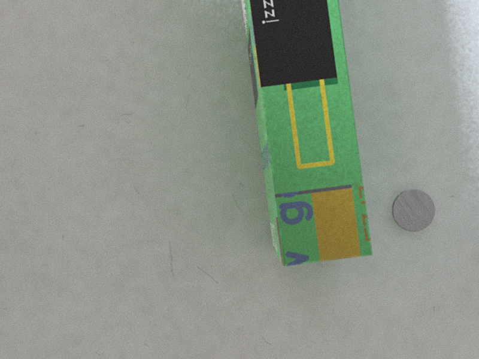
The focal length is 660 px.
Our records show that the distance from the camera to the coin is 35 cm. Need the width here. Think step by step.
Depth ≈ 35.0 cm (as stated)
Endpoints: (392, 210), (434, 210)
Apparent size = 434 - 392 = 42 px
Real size = depth * apparent size / focal length = 35.0 * 42 / 660 = 2.2 cm
